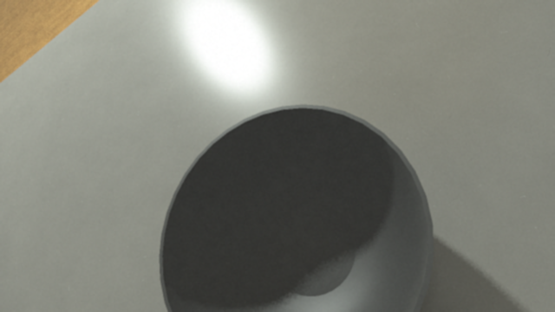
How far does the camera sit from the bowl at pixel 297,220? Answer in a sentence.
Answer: The bowl at pixel 297,220 has a depth from the camera of 32 cm.
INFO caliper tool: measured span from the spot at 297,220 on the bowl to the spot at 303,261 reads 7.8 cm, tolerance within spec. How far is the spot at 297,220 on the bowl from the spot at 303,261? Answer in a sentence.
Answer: The 3D distance between the spot at 297,220 on the bowl and the spot at 303,261 comes to 7.8 cm.
